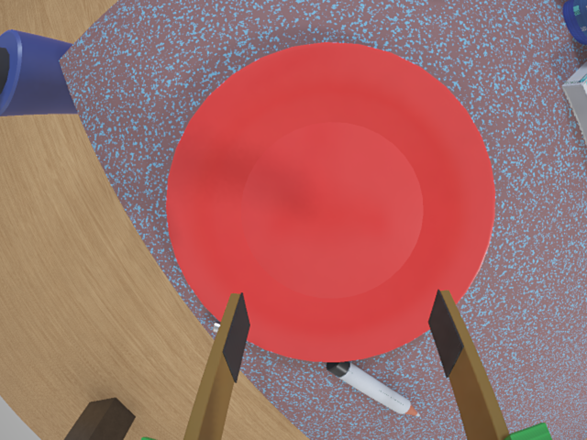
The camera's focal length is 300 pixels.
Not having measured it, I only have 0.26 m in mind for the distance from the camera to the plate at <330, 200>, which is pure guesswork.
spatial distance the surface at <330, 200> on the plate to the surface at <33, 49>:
0.32 m
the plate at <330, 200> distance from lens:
0.19 m
